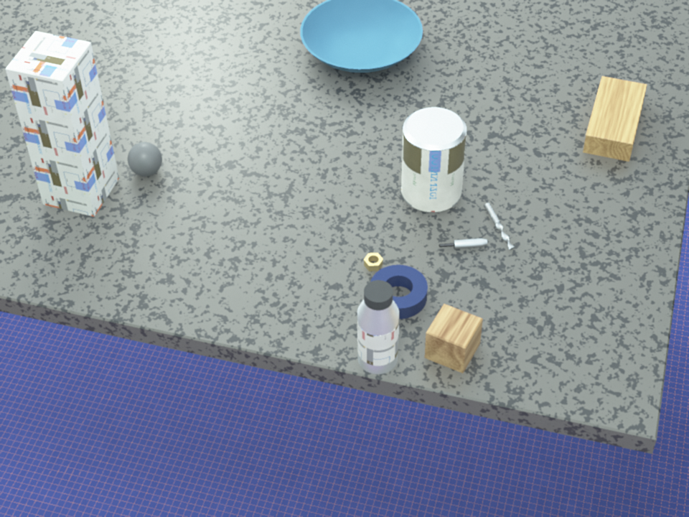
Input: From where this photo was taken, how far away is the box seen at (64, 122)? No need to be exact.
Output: approx. 1.4m
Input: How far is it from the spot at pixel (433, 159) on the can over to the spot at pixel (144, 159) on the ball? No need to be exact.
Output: approx. 0.4m
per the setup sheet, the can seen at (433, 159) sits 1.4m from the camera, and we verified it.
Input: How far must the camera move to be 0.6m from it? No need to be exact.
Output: 0.8m
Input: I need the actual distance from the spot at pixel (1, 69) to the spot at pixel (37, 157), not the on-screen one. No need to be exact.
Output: approx. 0.3m
